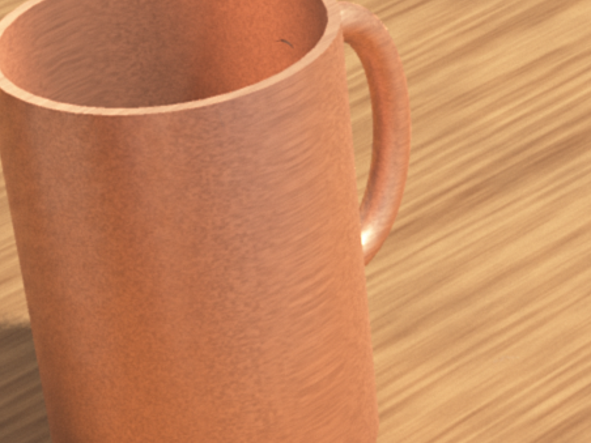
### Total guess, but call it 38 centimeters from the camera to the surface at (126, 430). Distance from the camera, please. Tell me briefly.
Somewhere near 53 centimeters.

